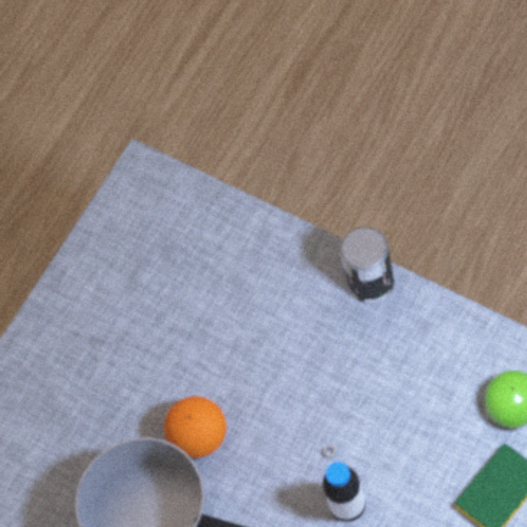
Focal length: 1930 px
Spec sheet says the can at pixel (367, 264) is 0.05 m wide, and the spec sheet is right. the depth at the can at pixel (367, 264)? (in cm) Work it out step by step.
Physical size ≈ 5.0 cm (as stated)
Endpoints: (344, 270), (389, 259)
Size in the image = √((389 - 344)² + (270 - 259)²) = 46 px
Depth = focal length · physical size / size in the image = 1930 · 5.0 / 46 = 209.8 cm
